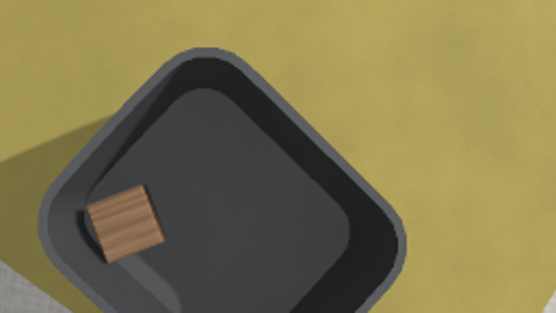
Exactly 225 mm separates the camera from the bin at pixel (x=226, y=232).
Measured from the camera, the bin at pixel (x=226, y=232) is 225 mm away.
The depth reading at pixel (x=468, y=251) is 242 mm.
